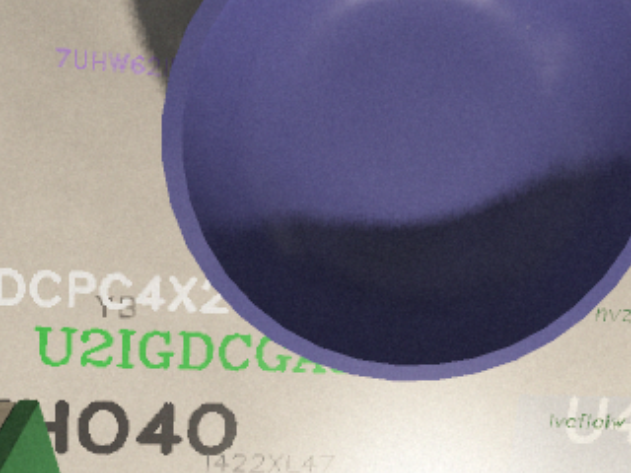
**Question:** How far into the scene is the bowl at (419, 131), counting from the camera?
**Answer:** Estimated at 190 millimetres.

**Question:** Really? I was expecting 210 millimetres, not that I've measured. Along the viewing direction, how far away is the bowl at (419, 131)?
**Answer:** The depth is 190 millimetres.

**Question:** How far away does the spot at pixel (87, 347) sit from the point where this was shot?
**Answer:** About 206 millimetres from the camera.

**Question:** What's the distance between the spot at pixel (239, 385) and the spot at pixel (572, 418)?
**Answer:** My estimate is 67 millimetres.

